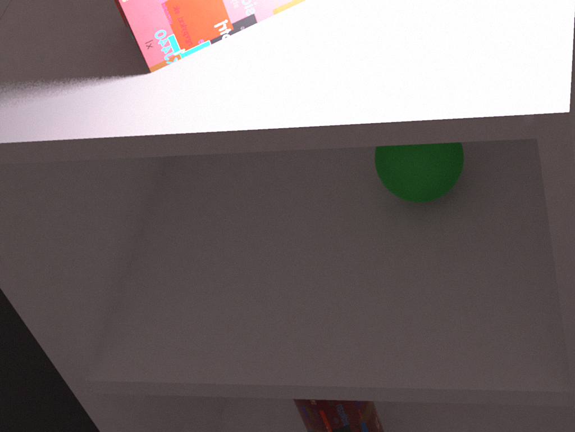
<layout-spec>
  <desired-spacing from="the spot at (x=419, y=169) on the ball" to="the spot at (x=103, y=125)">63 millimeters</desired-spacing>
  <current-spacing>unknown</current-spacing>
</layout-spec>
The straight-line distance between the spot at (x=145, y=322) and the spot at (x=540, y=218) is 258 millimeters.
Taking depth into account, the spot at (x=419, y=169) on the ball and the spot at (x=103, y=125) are 231 millimeters apart.
